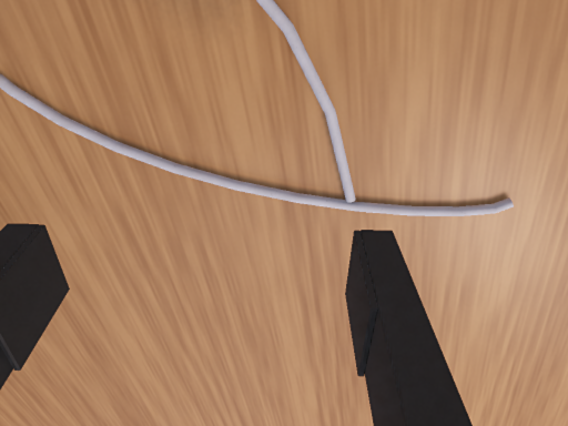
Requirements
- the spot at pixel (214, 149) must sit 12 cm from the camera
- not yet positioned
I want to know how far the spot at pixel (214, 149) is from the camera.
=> around 15.6 cm
